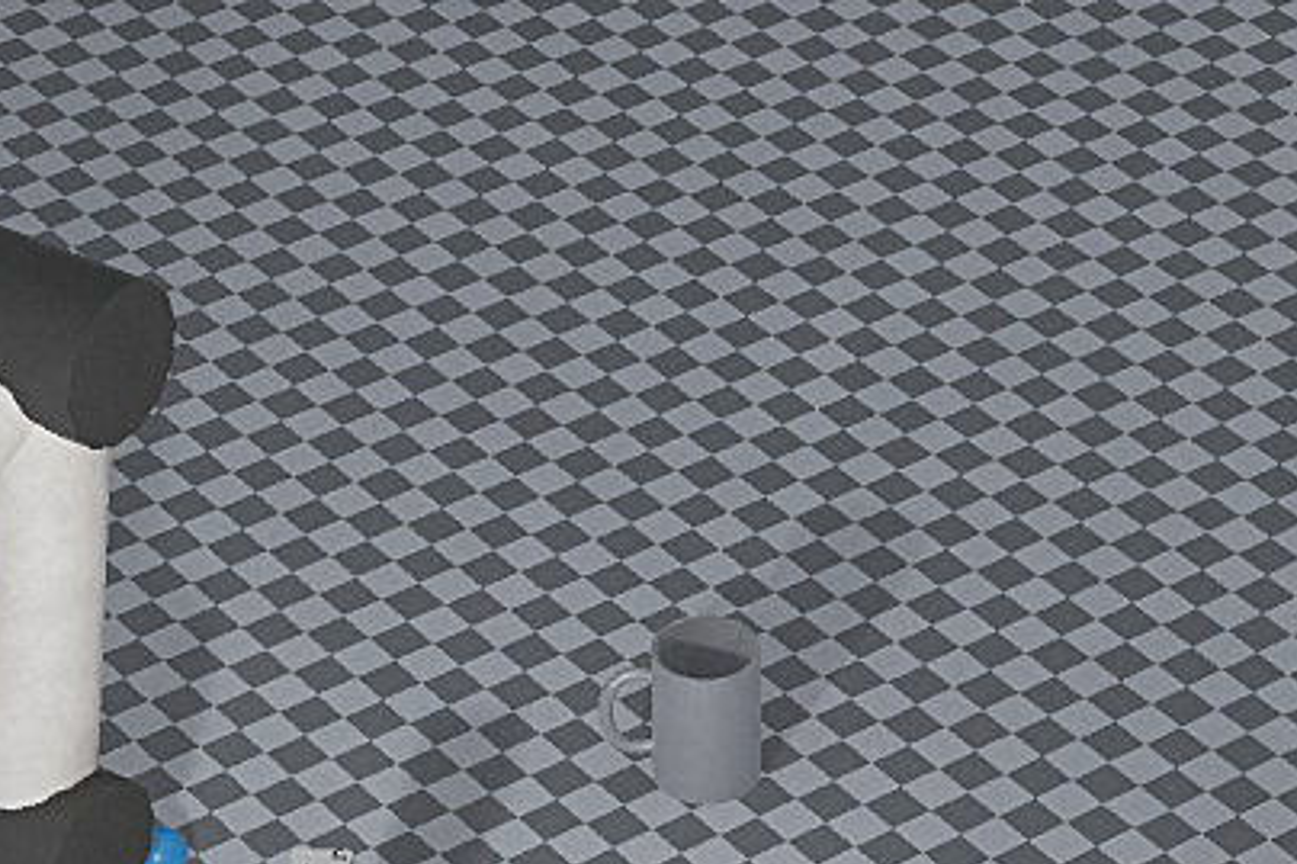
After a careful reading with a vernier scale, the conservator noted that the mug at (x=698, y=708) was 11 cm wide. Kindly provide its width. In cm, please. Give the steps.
Actual span ≈ 11.0 cm (as stated)
Answer: 11.0 cm
